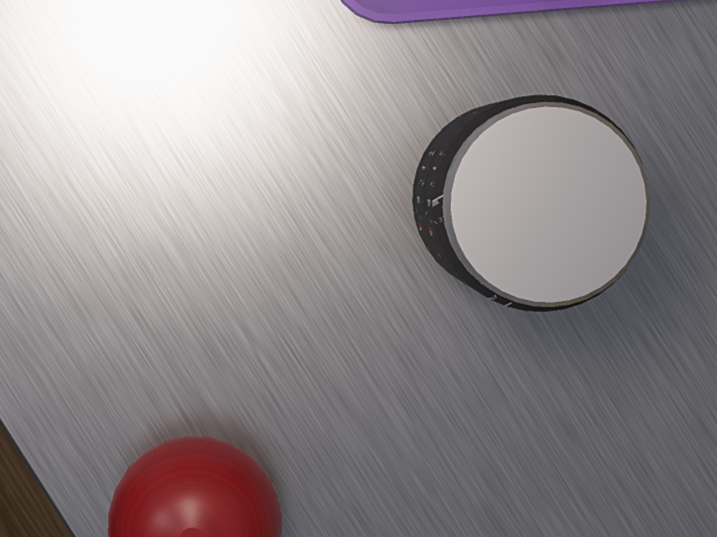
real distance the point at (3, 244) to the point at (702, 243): 328 mm.
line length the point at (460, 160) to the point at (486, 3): 147 mm.
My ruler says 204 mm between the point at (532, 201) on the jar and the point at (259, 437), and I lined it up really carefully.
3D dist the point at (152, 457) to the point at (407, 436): 127 mm.
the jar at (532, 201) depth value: 733 mm.
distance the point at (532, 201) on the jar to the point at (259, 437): 204 mm.
